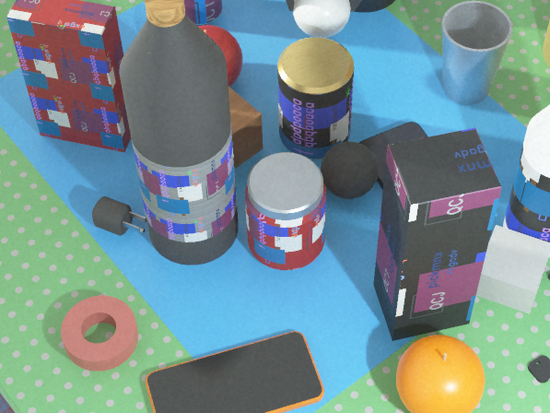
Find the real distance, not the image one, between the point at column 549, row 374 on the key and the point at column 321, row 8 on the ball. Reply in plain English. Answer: 42.1 centimetres or so.
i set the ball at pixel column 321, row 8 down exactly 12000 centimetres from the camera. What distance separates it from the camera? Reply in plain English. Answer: 12000 centimetres can't be right. It looks like about 115.5 centimetres.
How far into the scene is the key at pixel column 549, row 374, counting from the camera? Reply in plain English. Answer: Looks like 103.1 centimetres.
